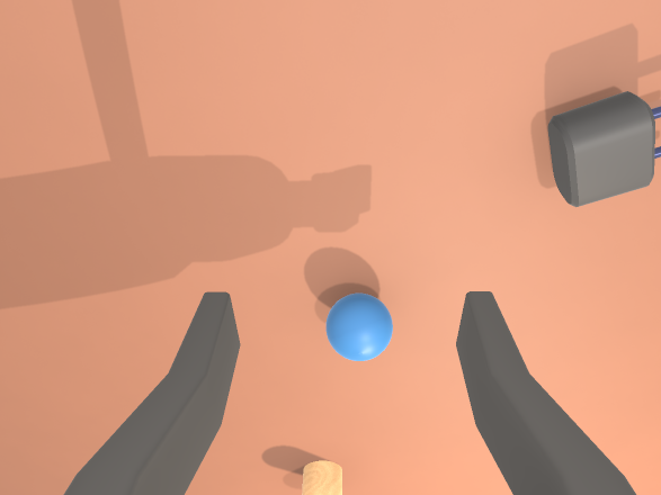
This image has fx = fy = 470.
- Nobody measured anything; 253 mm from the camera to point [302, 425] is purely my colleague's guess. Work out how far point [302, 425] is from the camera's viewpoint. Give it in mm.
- 349 mm
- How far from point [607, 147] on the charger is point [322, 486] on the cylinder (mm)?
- 314 mm
